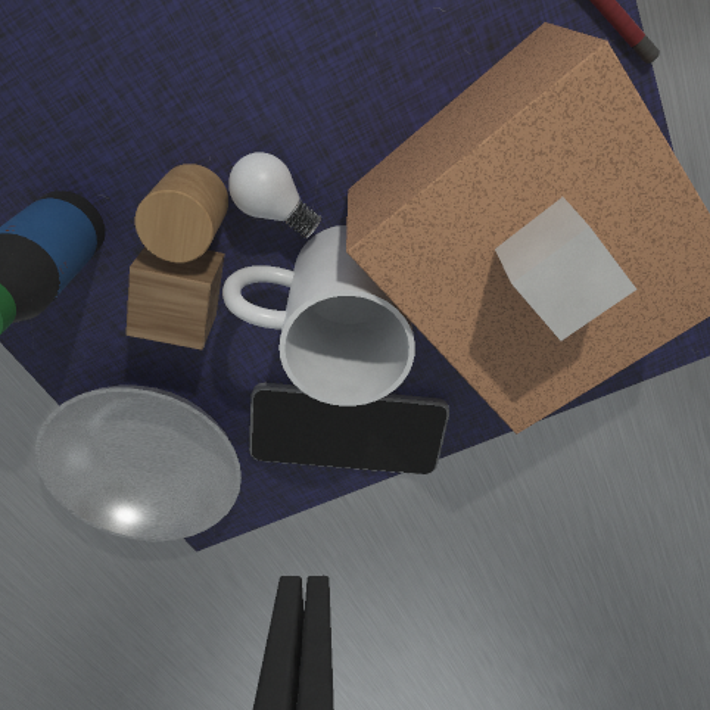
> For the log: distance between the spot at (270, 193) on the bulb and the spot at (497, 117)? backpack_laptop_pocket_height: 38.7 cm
roughly 12.9 cm
